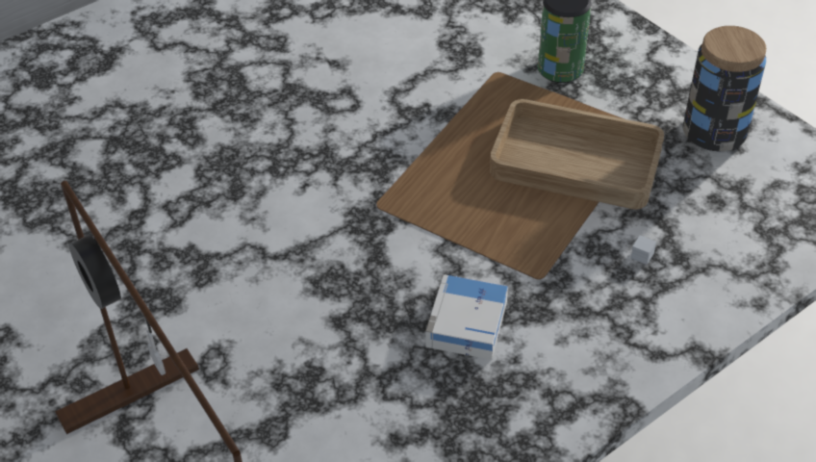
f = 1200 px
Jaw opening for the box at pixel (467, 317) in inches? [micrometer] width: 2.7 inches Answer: 2.7
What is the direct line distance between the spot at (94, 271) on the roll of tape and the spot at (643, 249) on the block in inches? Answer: 23.2
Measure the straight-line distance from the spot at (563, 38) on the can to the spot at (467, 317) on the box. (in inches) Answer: 16.1
